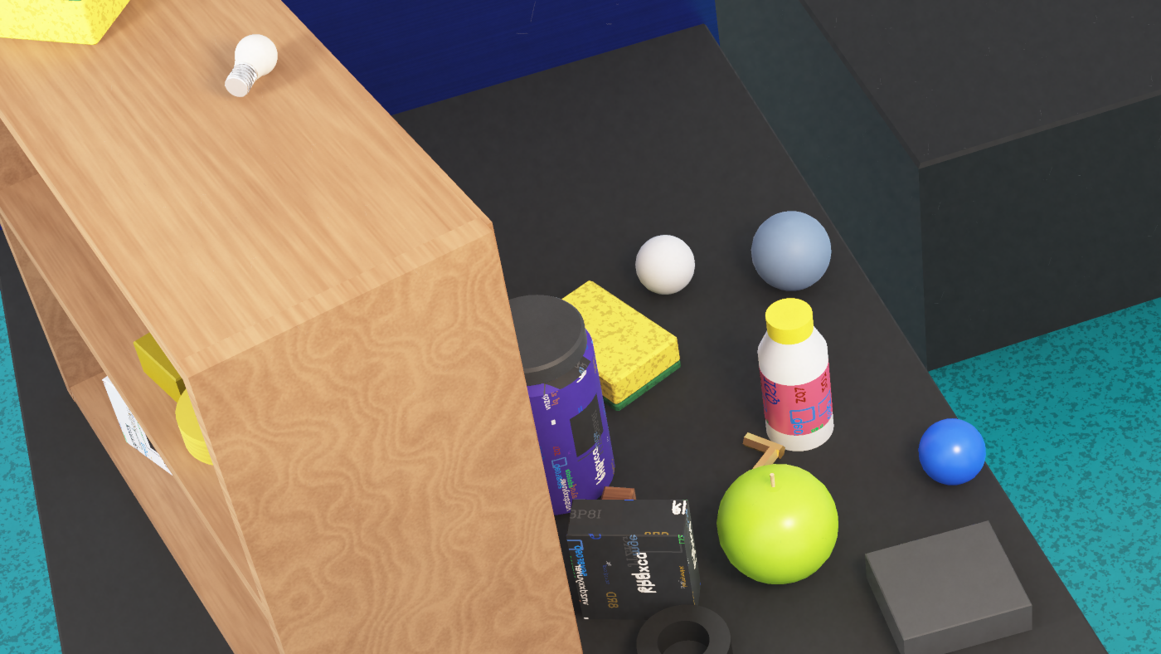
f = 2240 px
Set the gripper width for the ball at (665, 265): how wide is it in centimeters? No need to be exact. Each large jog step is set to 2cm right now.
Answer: about 4cm
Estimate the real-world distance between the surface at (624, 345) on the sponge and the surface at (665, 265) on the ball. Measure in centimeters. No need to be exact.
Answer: about 8cm
